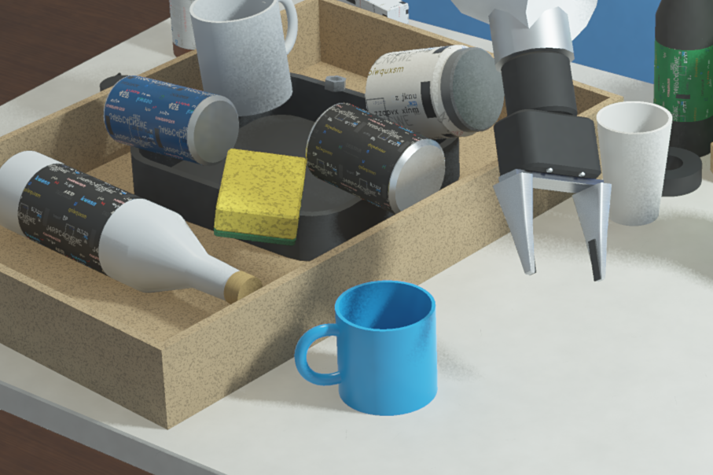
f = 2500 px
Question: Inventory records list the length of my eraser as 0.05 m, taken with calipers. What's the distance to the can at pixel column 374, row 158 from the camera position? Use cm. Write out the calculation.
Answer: Real size: about 12.6 cm
Edge pixels: (311, 131), (439, 188)
Apparent size = sqrt((439 - 311)^2 + (188 - 131)^2) = 140 px
Distance from the camera = focal length * real size / apparent size = 2500 * 12.6 / 140 = 225.0 cm
